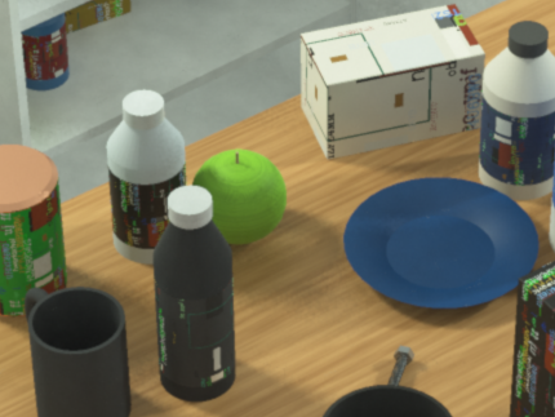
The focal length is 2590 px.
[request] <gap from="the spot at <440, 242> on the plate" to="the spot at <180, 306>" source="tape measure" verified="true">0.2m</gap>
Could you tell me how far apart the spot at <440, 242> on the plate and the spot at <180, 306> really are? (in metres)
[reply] 0.2
